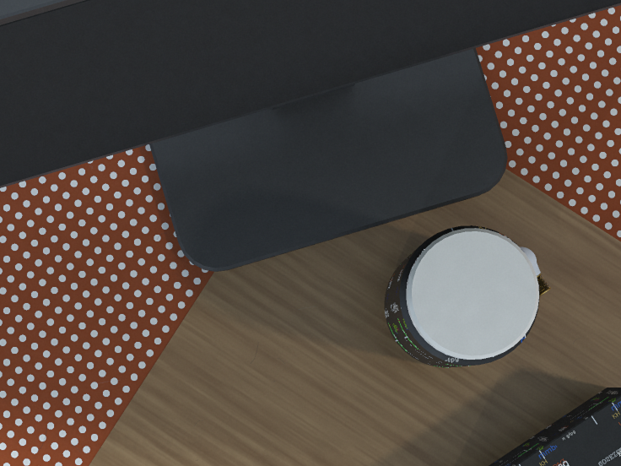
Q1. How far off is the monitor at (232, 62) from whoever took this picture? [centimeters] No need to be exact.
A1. 82 cm

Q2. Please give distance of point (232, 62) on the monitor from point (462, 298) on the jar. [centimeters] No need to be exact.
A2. 20 cm

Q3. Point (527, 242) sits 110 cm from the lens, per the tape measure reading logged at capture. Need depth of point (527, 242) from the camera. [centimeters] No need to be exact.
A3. 110 cm

